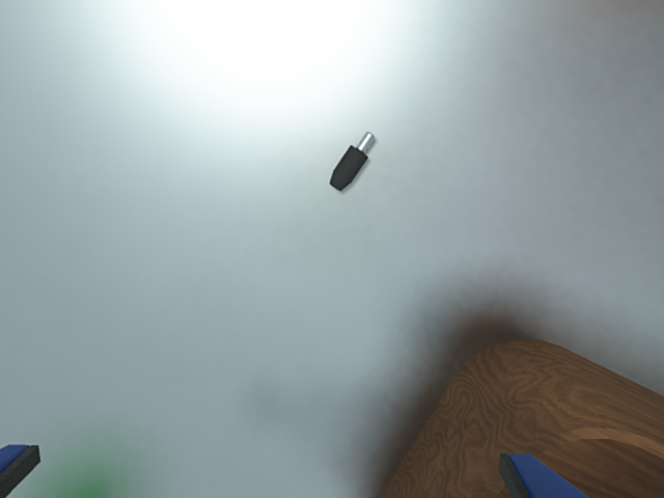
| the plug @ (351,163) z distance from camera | 26.2 centimeters |
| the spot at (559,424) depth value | 21.6 centimeters |
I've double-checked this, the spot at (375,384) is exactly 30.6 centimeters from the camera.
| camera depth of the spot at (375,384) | 30.6 centimeters |
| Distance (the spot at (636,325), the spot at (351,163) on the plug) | 19.3 centimeters |
